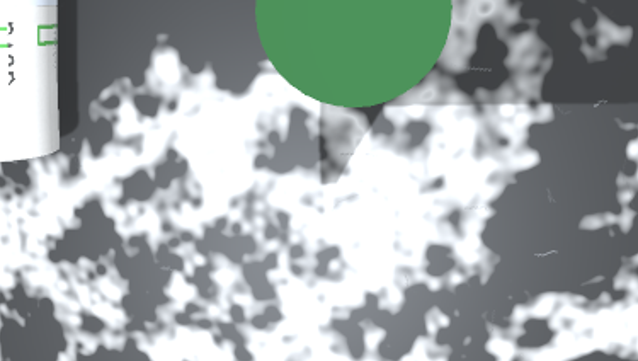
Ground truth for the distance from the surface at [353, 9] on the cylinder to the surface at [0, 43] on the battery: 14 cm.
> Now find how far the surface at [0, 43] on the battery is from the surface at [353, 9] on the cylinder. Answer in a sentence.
The vector from the surface at [353, 9] on the cylinder to the surface at [0, 43] on the battery has a length of 14 cm.
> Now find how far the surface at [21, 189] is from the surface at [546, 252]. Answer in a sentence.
Measured in 3D, the distance from the surface at [546, 252] to the surface at [21, 189] is 19.4 cm.
